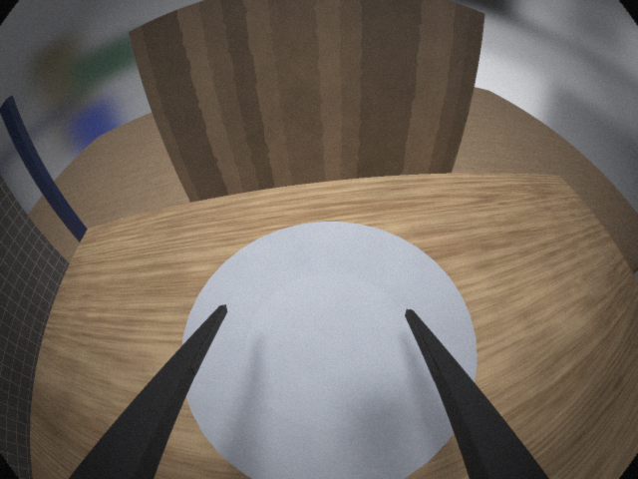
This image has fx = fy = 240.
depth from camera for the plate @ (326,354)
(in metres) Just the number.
0.133
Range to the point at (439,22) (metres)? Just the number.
0.332
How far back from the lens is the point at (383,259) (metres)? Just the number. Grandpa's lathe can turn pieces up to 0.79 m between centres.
0.168
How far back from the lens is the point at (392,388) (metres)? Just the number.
0.116
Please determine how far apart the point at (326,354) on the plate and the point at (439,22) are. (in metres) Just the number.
0.655
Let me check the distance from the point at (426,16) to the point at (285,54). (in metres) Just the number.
0.332
